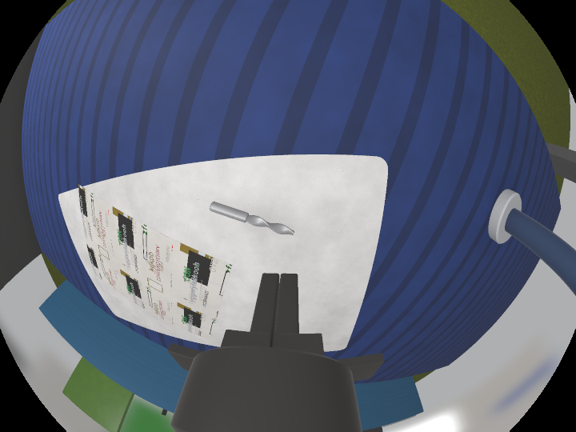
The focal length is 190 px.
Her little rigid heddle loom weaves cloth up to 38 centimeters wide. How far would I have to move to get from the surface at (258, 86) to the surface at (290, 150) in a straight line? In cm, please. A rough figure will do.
7
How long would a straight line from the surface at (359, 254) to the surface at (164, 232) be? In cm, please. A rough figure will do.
23
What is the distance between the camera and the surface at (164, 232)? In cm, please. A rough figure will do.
20
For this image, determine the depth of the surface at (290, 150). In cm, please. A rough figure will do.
16
